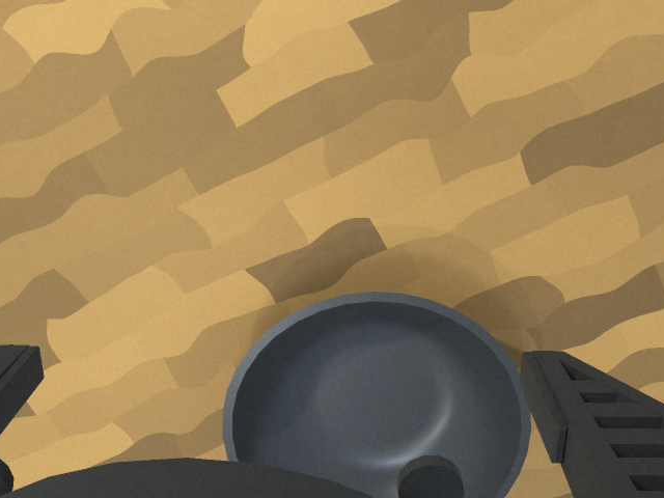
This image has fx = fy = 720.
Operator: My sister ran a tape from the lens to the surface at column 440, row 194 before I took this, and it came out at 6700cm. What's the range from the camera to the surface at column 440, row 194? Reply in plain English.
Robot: About 22cm, going by the photo. Is 6700cm a typo?
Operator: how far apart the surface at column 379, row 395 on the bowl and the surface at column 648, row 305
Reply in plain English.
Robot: I get 9.2cm.
